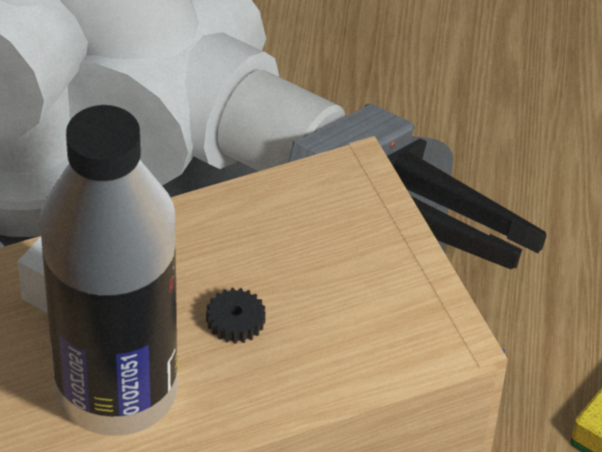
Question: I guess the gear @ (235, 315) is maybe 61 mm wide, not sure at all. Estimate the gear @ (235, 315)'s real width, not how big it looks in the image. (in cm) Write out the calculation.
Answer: Depth ~ 103.1 cm
Opposite edges: (206, 315), (265, 315)
Apparent span = 265 - 206 = 59 px
Focal length ~ 2190 px
Physical span = depth * apparent span / focal length = 103.1 * 59 / 2190 = 2.8 cm
